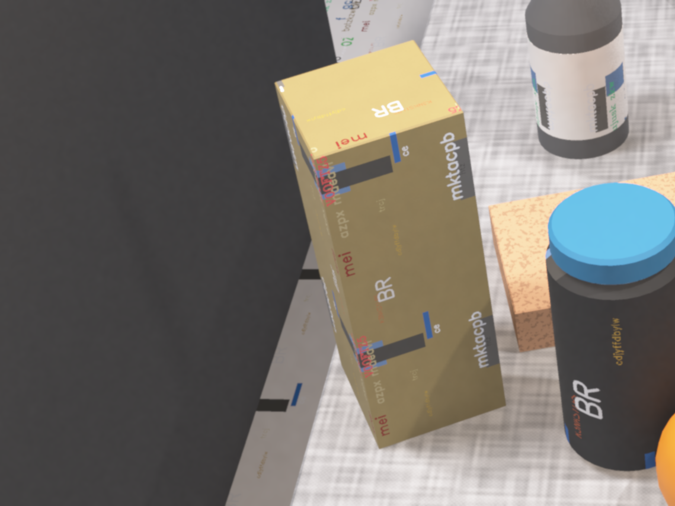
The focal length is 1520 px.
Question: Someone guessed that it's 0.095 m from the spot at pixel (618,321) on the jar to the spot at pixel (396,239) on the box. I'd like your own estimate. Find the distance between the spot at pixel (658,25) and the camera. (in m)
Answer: 1.06

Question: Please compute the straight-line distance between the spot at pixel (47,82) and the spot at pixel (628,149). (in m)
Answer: 0.502

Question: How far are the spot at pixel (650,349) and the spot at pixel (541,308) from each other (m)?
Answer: 0.122

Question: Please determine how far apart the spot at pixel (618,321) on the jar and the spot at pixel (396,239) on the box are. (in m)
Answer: 0.111

